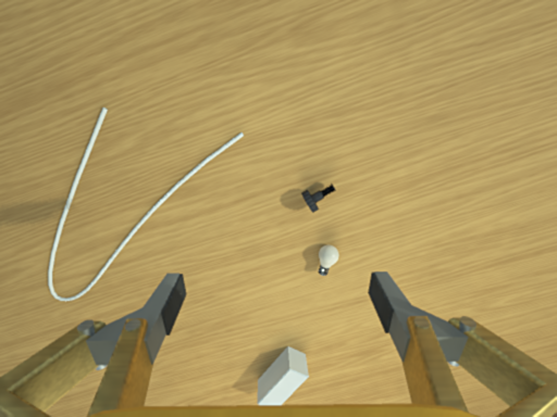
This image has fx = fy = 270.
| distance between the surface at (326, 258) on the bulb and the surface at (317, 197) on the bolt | 9 centimeters |
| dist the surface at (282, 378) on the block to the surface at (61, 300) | 34 centimeters |
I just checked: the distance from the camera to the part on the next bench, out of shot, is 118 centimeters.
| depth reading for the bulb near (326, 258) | 36 centimeters |
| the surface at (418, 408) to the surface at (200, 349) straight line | 47 centimeters |
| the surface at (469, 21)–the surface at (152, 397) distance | 71 centimeters |
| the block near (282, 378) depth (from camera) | 42 centimeters |
